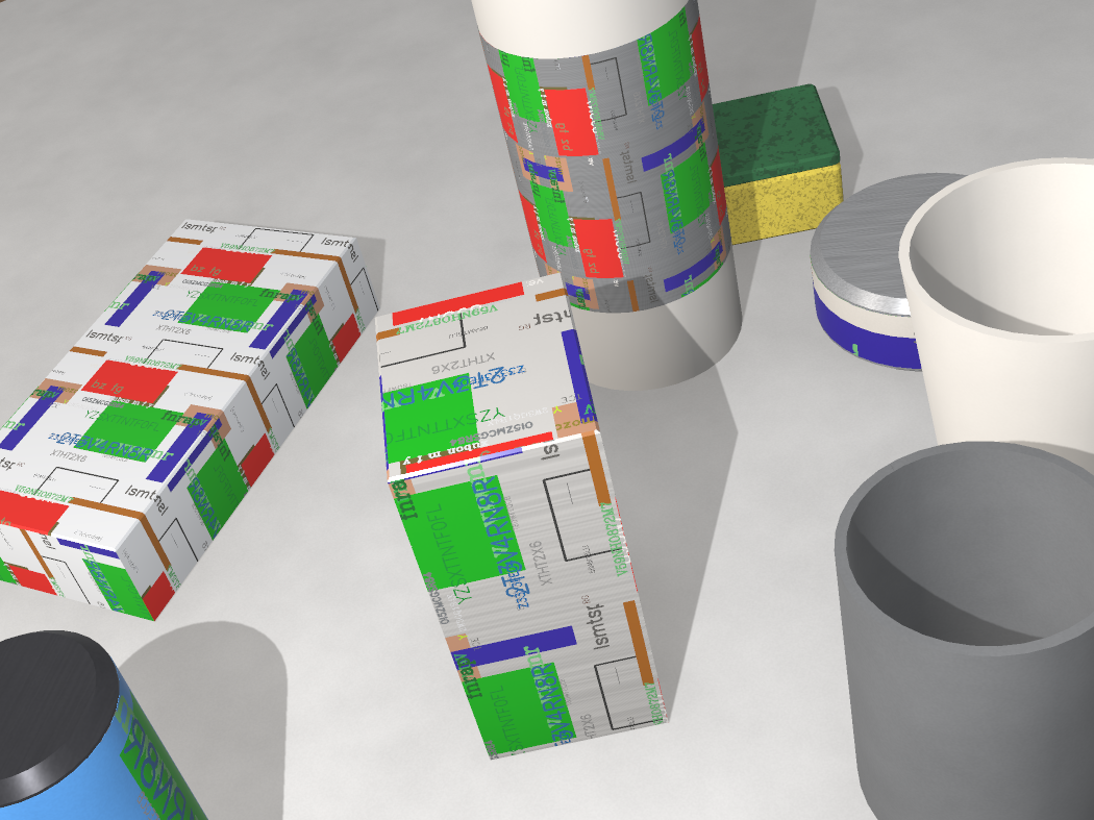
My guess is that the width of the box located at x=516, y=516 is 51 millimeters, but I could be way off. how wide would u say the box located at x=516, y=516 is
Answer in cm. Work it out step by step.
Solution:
Depth ≈ 43.0 cm
Edge pixels: (411, 545), (614, 497)
Size in the image = √((614 − 411)² + (545 − 497)²) = 209 px
Focal length ≈ 1560 px
Actual size = depth × size in the image ÷ focal length = 43.0 × 209 ÷ 1560 = 5.8 cm
